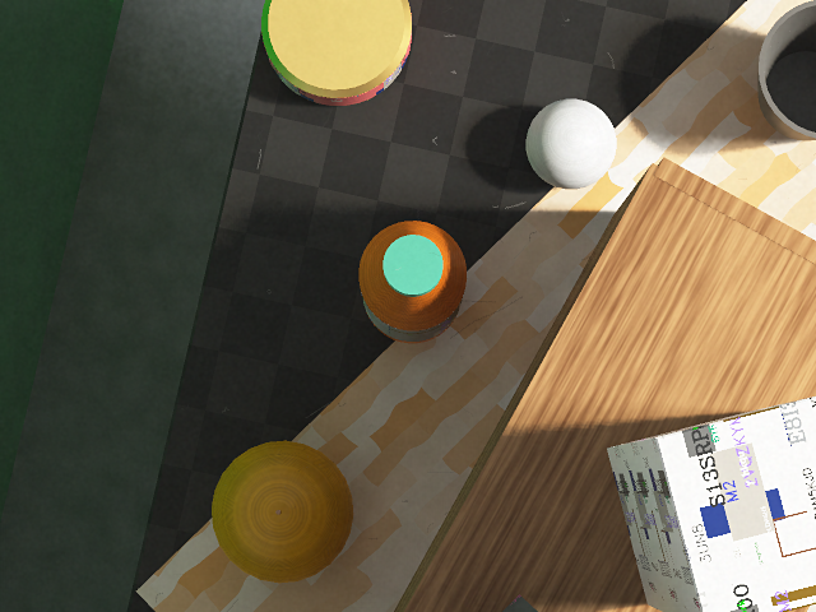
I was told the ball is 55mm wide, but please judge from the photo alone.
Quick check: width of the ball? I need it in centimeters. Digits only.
4.9
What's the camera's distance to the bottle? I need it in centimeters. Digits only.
113.1
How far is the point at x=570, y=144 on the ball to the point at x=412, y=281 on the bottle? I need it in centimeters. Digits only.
17.2
